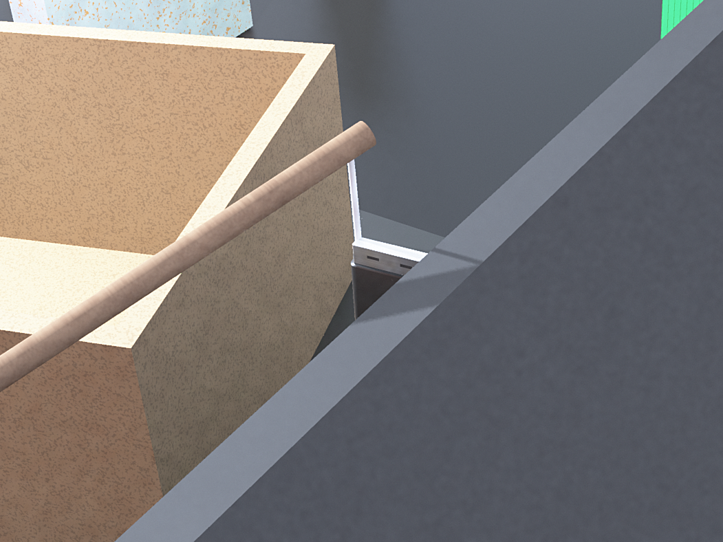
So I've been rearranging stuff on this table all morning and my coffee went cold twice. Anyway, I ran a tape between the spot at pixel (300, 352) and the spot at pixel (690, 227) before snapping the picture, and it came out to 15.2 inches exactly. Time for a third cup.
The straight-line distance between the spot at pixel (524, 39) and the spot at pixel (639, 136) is 113.5 inches.
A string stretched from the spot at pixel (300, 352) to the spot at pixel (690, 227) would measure 15.2 inches.
